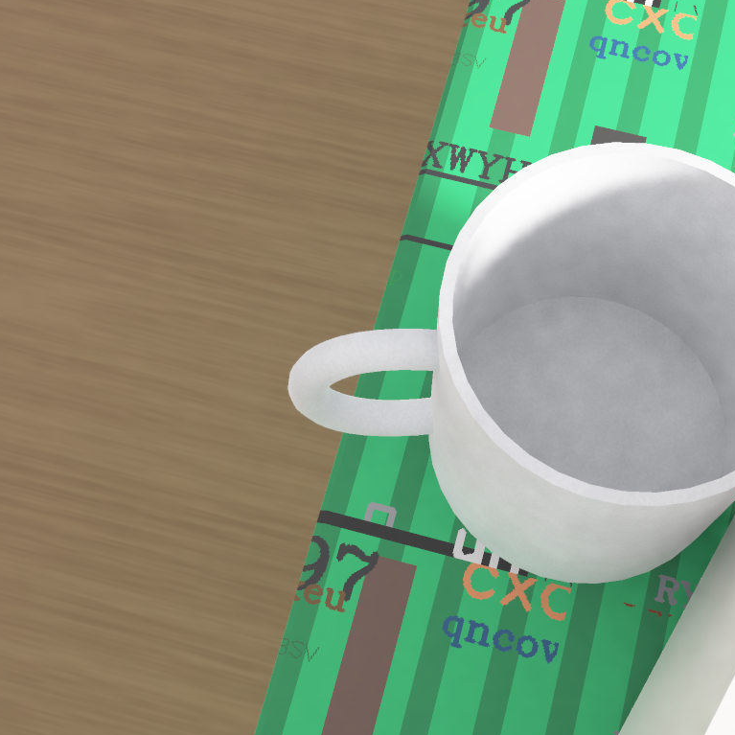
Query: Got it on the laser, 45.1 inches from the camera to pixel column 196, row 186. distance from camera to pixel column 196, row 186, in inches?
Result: I'll go with the given 45.1 inches.
